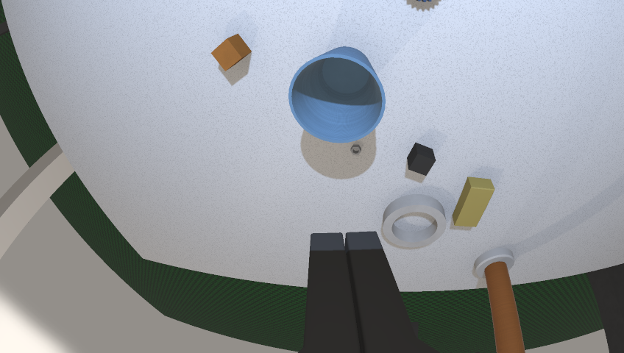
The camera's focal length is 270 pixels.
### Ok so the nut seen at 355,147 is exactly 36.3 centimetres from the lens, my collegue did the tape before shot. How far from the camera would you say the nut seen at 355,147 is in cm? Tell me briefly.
You said it's 36.3 centimetres.

